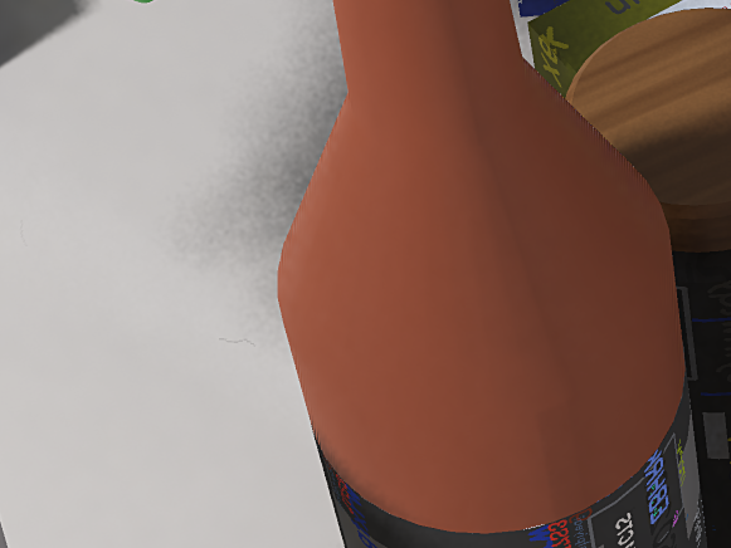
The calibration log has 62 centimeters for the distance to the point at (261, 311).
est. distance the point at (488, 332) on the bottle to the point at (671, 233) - 6.7 centimeters.
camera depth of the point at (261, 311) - 62 centimeters.
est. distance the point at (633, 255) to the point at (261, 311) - 19.4 centimeters.
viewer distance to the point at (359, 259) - 42.5 centimeters.
